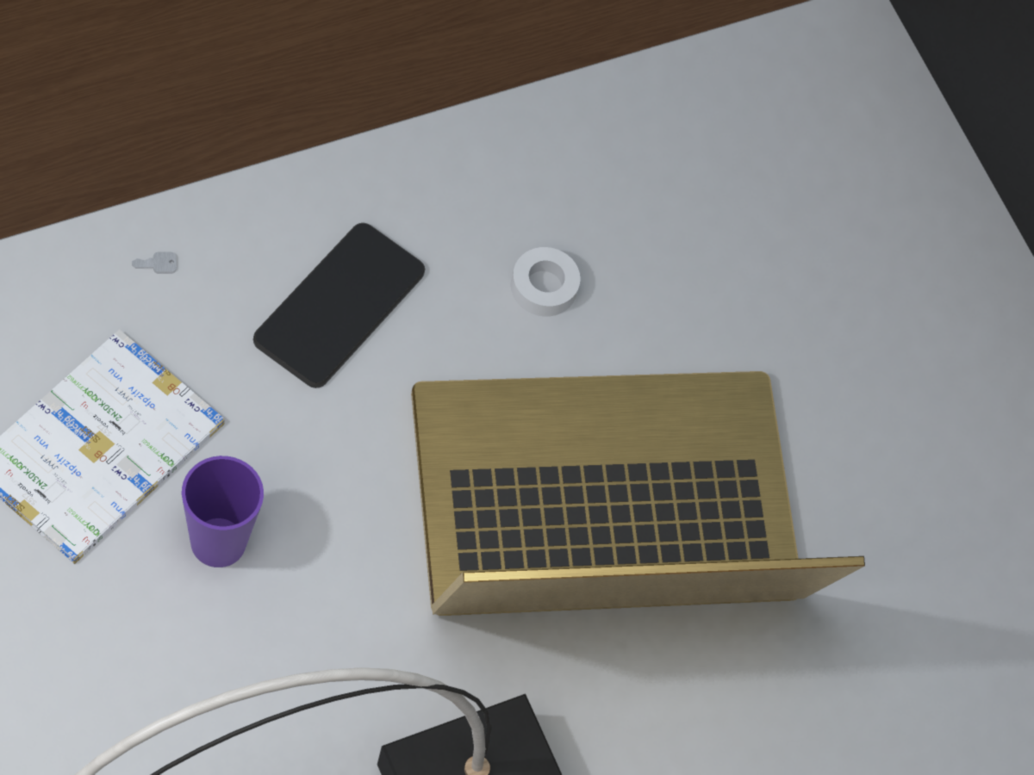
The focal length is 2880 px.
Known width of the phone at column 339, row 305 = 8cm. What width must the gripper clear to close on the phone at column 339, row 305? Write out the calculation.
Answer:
Actual span = 8.0 cm (as stated)
No estimate is needed, so the answer is 8.0 cm.
